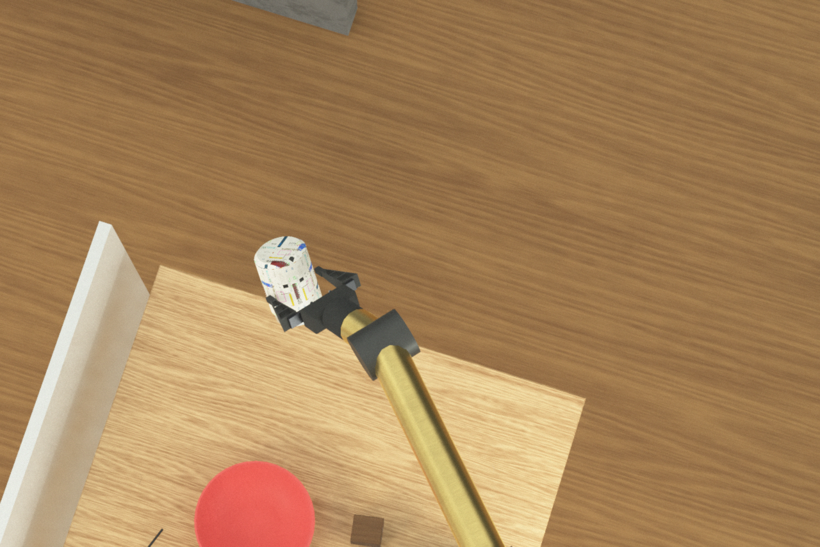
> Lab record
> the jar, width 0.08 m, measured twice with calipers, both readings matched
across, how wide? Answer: 0.08 m
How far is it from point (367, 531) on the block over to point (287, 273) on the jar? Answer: approximately 0.45 m
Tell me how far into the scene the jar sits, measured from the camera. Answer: approximately 3.71 m
